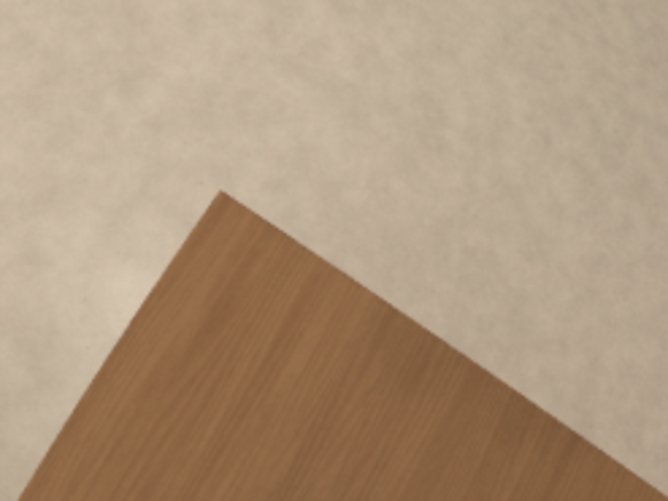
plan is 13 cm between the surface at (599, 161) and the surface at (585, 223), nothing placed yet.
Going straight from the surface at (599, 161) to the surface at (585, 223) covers 18 cm.
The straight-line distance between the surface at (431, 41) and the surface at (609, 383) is 88 cm.
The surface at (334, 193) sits 126 cm from the camera.
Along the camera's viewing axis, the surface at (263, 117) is 126 cm out.
